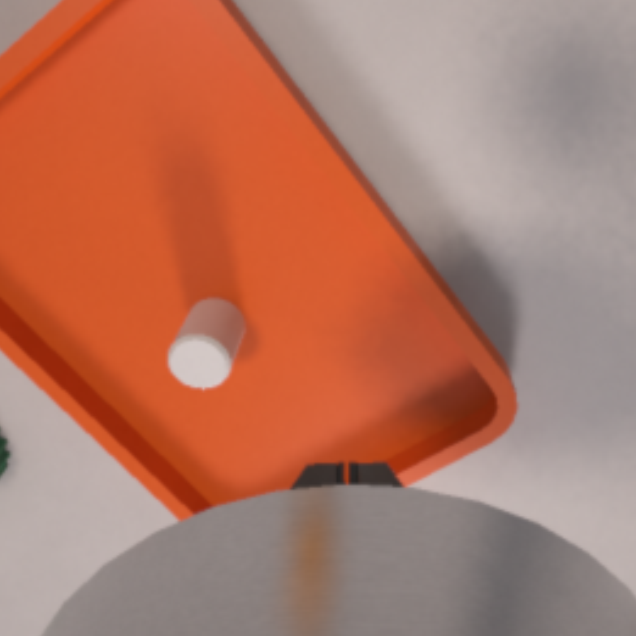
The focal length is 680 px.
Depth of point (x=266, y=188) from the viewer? 0.232 m.
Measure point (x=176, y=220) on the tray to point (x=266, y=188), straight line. 0.035 m.
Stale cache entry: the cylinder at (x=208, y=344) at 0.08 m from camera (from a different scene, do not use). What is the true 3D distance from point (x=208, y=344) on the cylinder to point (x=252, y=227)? 0.043 m.
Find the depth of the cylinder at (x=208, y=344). 0.233 m.
